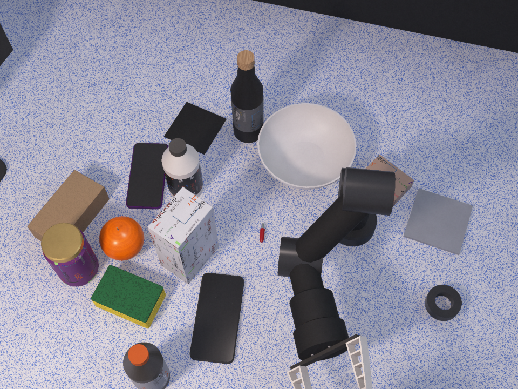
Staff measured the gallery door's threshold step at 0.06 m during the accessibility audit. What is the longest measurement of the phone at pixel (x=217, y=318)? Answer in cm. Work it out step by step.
Distance from the camera ≈ 123.5 cm
Opposite edges: (211, 361), (222, 274)
Apparent span = √((222 - 211)² + (361 - 274)²) = 88 px
Focal length ≈ 710 px
True span = distance from the camera · apparent span / focal length = 123.5 · 88 / 710 = 15.3 cm
